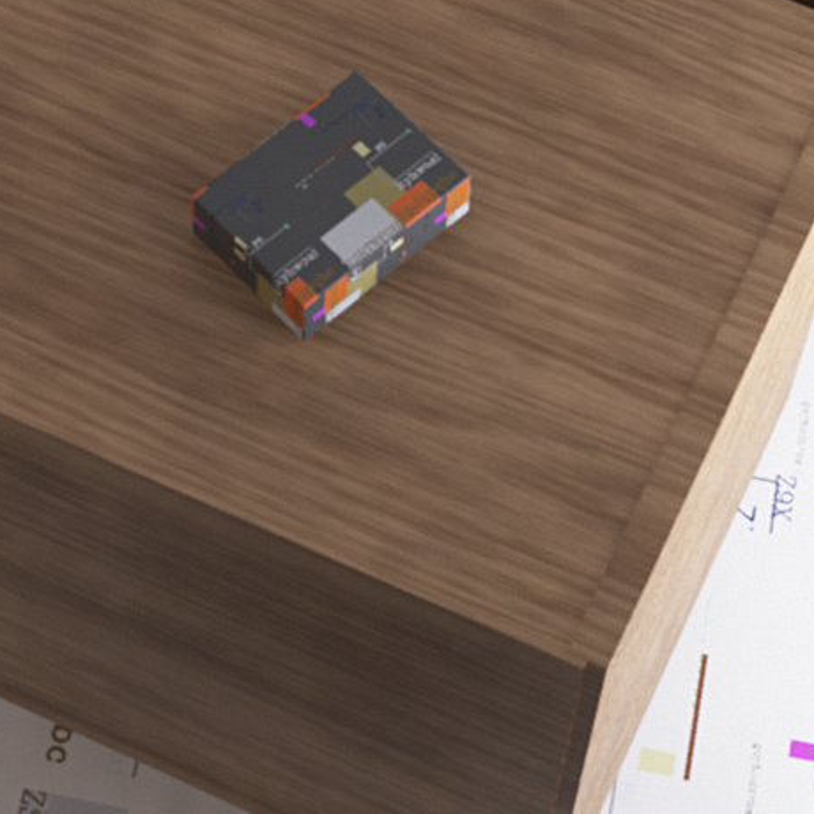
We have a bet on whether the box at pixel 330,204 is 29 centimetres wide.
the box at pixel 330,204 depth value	134 centimetres.
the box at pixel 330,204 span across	10 centimetres.
